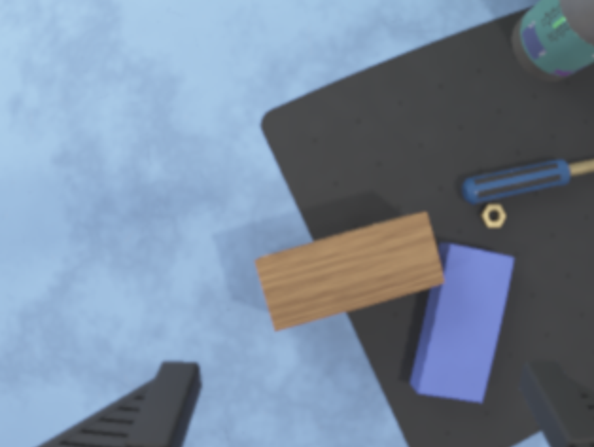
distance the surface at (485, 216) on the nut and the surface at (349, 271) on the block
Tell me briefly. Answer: About 4.1 inches.
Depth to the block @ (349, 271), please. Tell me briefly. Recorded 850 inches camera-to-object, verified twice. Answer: It looks closer to 10.5 inches, so I'd double-check that 850 inches.
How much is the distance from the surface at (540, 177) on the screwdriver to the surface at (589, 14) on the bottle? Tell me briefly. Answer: ~4.2 inches
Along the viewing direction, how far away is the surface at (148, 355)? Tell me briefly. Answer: Estimated at 12.6 inches.
